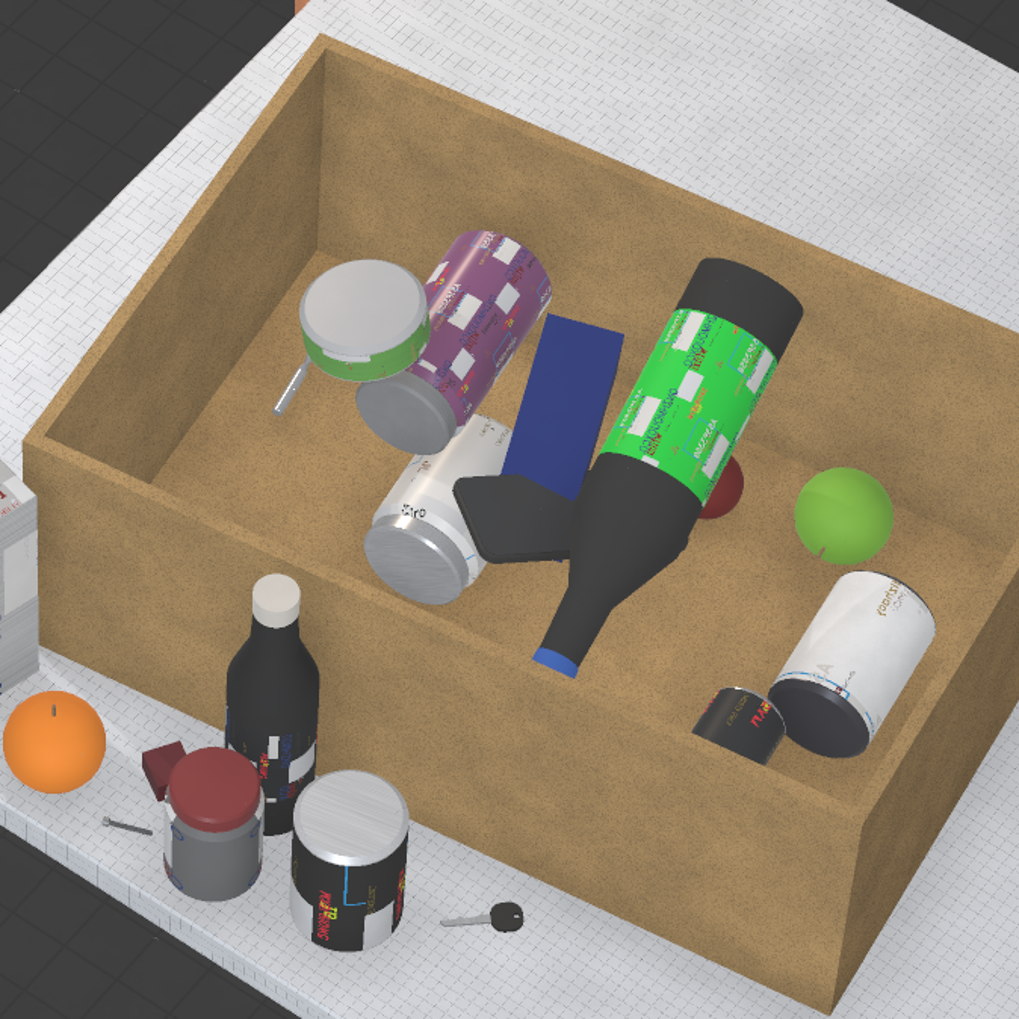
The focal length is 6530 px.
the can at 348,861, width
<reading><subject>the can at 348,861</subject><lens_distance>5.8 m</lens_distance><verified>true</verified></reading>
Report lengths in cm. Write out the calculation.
Distance from the camera = 580.0 cm (from the question)
Endpoints: (292, 857), (405, 864)
Size in the image = sqrt((405 - 292)^2 + (864 - 857)^2) = 113 px
Real size = distance from the camera * size in the image / focal length = 580.0 * 113 / 6530 = 10.0 cm
